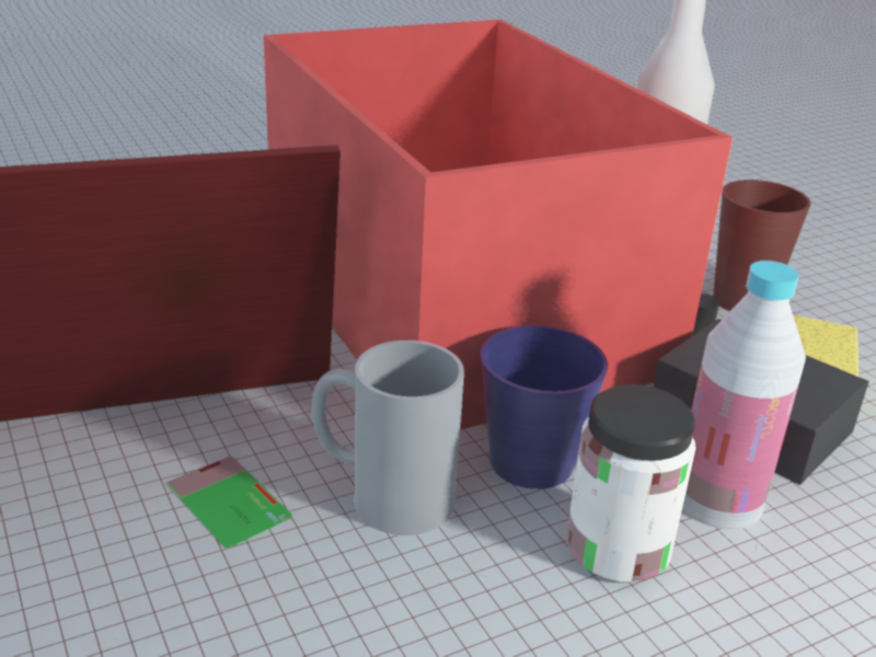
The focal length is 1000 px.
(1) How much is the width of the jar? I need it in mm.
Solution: Around 69 millimetres
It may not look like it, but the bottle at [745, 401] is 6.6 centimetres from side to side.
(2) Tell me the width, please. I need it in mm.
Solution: 66 millimetres
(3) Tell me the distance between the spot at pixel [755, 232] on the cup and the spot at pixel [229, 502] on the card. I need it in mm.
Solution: Around 568 millimetres
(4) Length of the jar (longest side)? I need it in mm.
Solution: Around 134 millimetres
